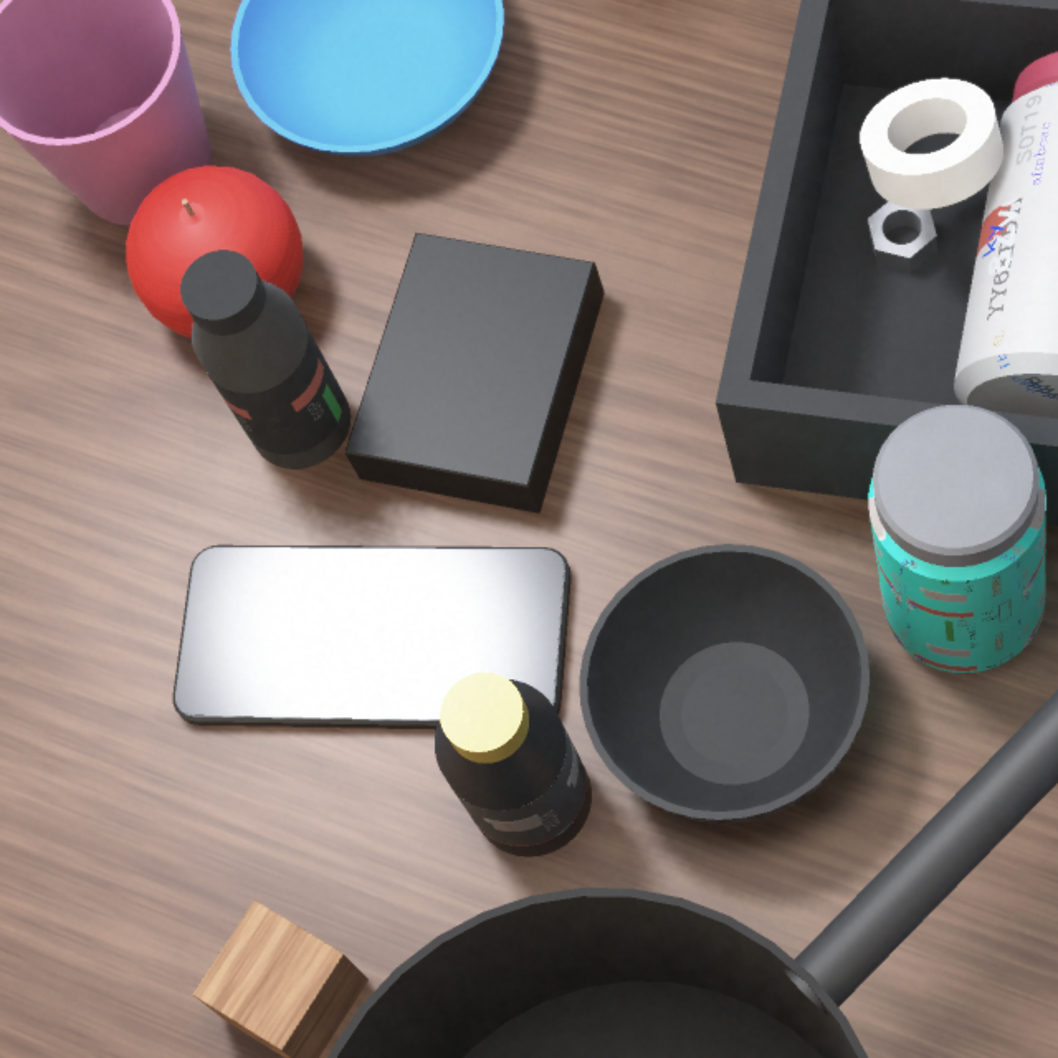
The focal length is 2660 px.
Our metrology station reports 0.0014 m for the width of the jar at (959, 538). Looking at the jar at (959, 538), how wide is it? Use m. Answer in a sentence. Roughly 0.061 m. The 0.0014 m figure must have the wrong number or unit.
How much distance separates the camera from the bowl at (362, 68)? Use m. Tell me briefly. Maybe 1.181 m.
